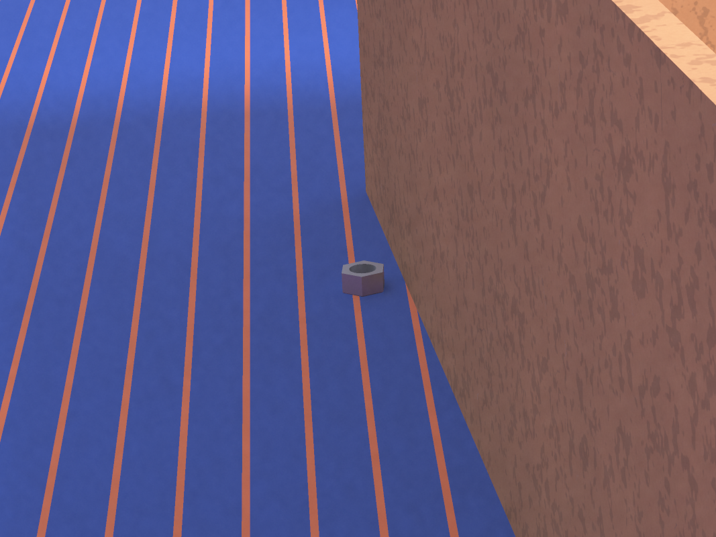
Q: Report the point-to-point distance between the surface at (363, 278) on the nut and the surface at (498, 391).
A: That's roughly 117 millimeters.
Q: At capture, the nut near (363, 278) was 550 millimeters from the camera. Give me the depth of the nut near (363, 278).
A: The depth is 550 millimeters.
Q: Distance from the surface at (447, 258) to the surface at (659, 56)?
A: 198 millimeters
